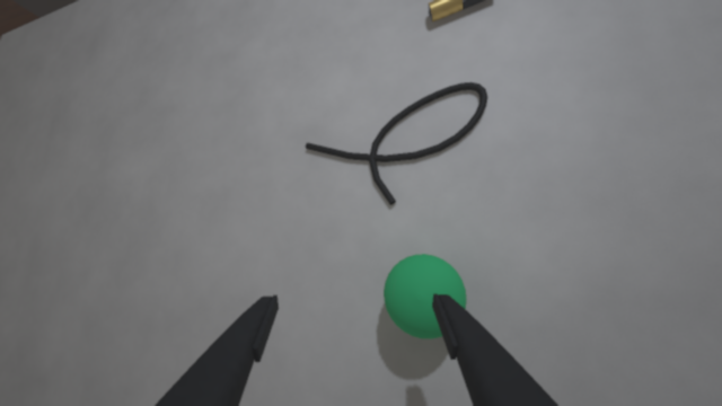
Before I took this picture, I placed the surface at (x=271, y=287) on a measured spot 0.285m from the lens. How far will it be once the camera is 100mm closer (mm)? 185mm
